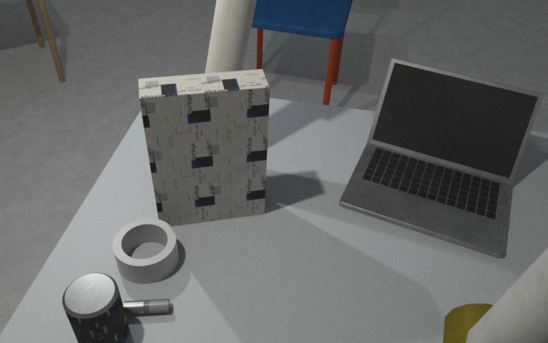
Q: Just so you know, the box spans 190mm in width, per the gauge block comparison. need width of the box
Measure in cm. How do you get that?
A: Actual span = 19.0 cm, as given
No estimate is needed, so the answer is 19.0 cm.
